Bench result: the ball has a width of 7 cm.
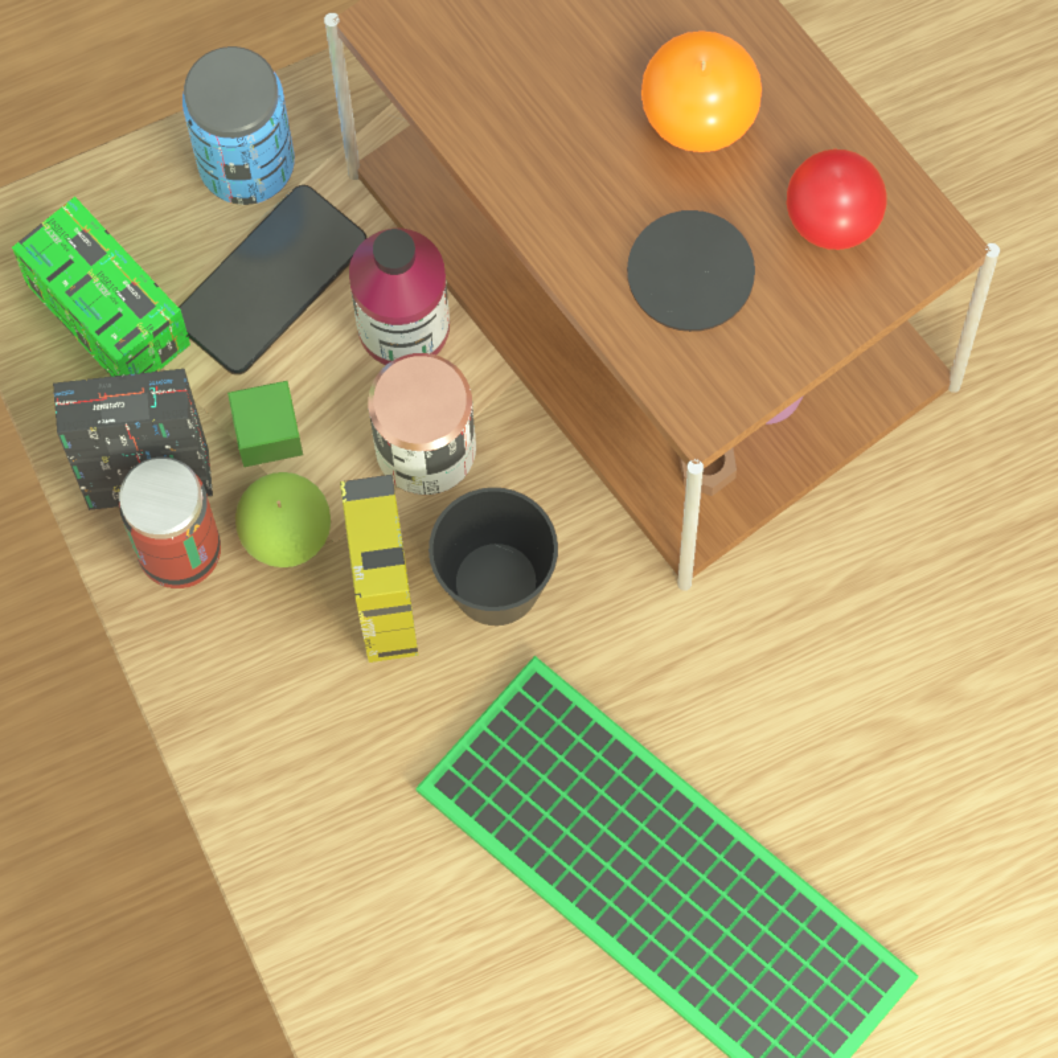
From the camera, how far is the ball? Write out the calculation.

Physical size ≈ 7.0 cm, as given
Opposite edges: (787, 199), (886, 199)
Size in the image = 886 − 787 = 99 px
Focal length ≈ 3760 px
Distance from the camera = focal length × physical size ÷ size in the image = 3760 × 7.0 ÷ 99 = 265.9 cm
